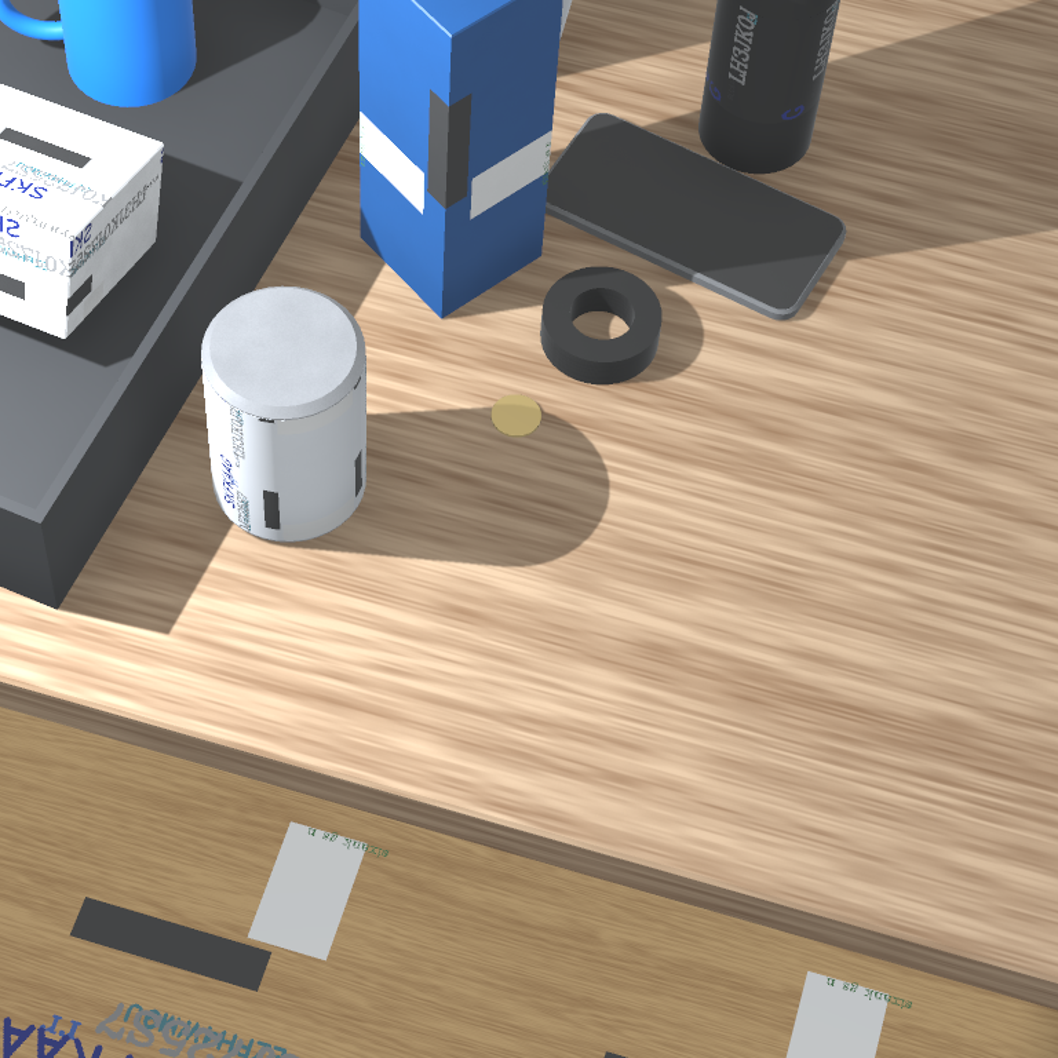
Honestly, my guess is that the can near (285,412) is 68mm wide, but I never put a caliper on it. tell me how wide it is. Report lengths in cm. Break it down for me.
Depth ≈ 121.9 cm
Edges: (207, 414), (365, 414)
Span in the image = 365 − 207 = 158 px
Focal length ≈ 2690 px
Physical span = depth × span in the image ÷ focal length = 121.9 × 158 ÷ 2690 = 7.2 cm
